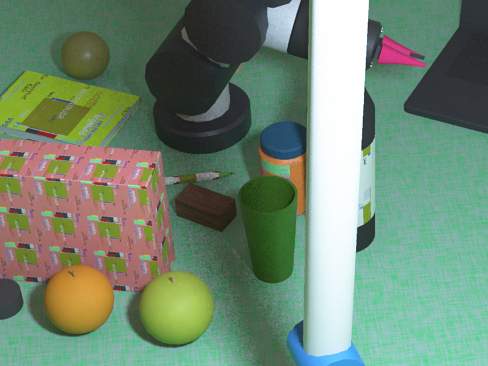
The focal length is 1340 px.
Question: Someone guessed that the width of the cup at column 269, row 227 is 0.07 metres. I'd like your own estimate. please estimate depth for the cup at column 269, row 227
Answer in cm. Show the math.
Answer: Physical size ≈ 5.6 cm
Edge pixels: (245, 229), (295, 229)
Size in the image = 295 − 245 = 50 px
Distance = focal length × physical size / size in the image = 1340 × 5.6 / 50 = 150.1 cm
